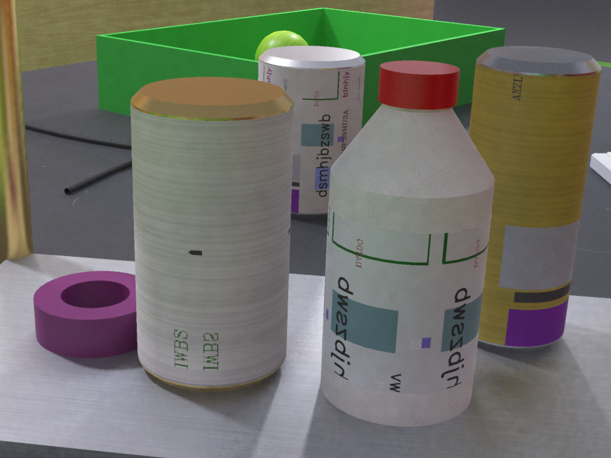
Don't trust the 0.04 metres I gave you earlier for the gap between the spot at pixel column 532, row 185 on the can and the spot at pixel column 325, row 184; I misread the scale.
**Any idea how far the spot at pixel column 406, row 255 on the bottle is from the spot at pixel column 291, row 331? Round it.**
Approximately 0.12 metres.

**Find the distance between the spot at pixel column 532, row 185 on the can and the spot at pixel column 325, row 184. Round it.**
Approximately 0.25 metres.

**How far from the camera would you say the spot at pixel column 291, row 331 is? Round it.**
Approximately 0.45 metres.

